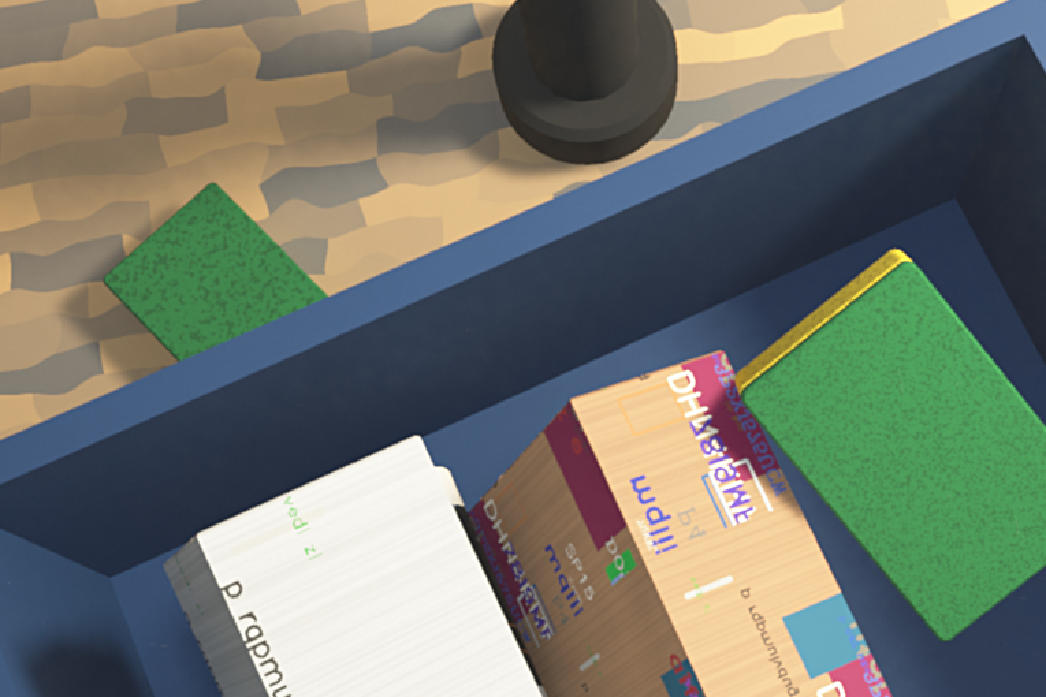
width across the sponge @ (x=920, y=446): 2.7 in
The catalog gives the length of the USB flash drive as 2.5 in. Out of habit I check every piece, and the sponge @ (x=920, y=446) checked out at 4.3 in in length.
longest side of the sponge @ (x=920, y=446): 4.3 in
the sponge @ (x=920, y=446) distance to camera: 23.2 in
